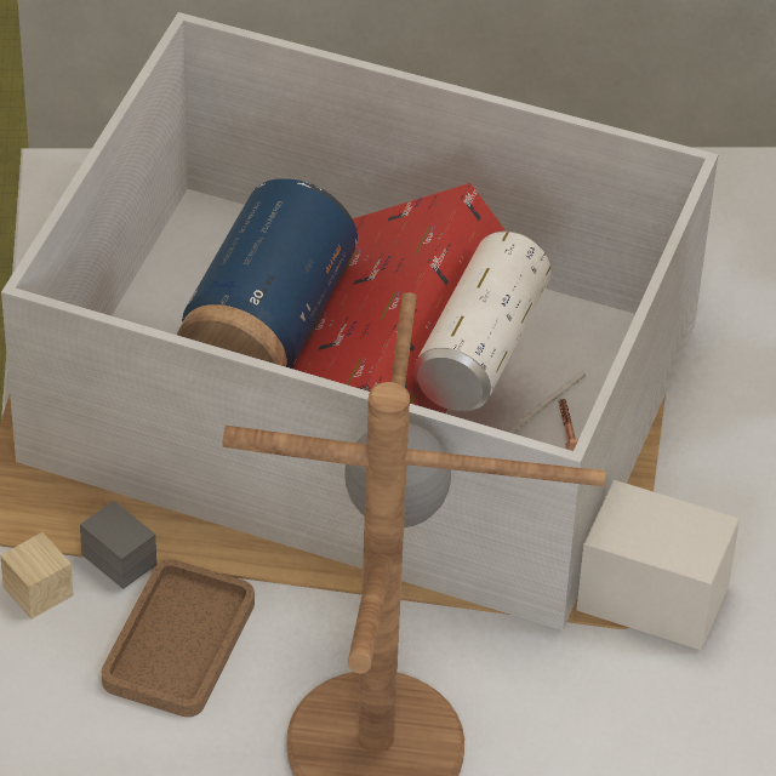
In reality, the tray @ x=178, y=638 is 0.07 m wide.
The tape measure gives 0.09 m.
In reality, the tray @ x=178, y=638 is 0.09 m wide.
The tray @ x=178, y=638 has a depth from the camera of 2.67 m.
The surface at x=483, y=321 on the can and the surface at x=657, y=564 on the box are 0.24 m apart.
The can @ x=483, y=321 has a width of 0.06 m.
